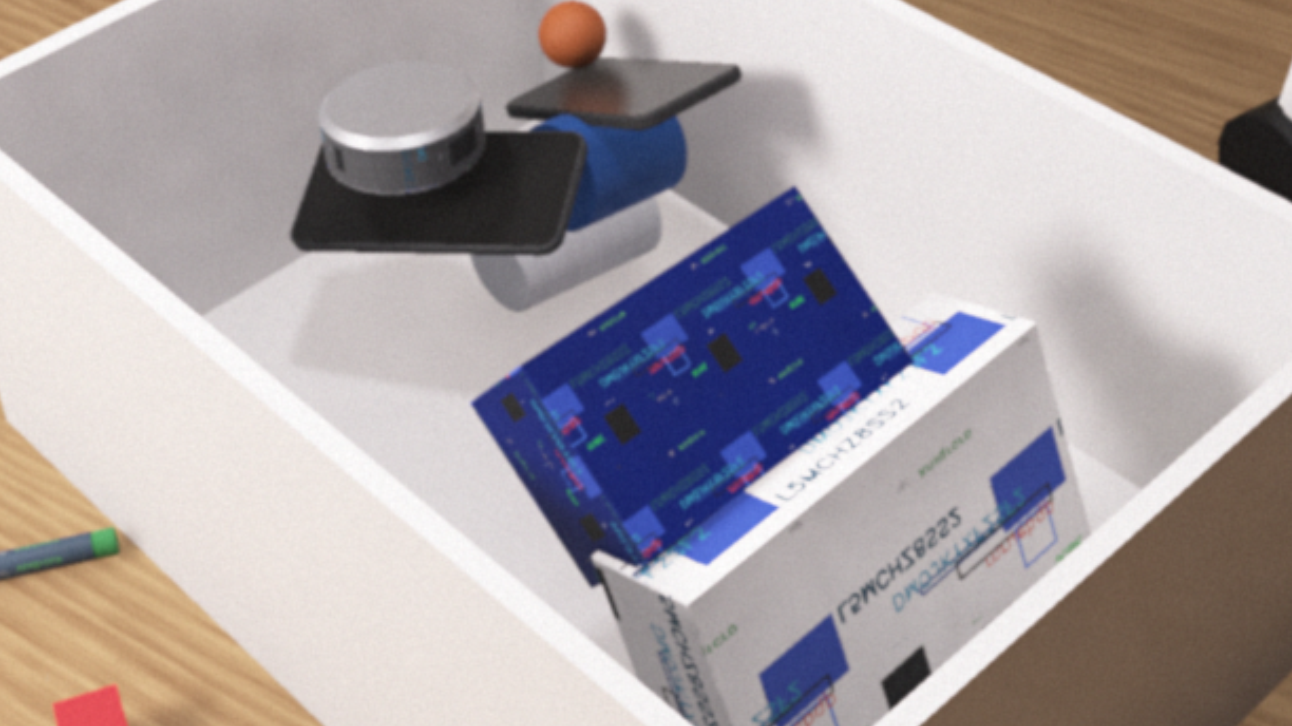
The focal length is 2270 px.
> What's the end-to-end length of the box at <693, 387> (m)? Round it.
approximately 0.17 meters
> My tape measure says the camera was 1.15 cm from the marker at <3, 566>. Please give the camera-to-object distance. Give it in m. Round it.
Roughly 1.15 meters. The 1.15 cm figure must have the wrong number or unit.
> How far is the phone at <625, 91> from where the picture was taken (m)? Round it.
approximately 1.23 meters
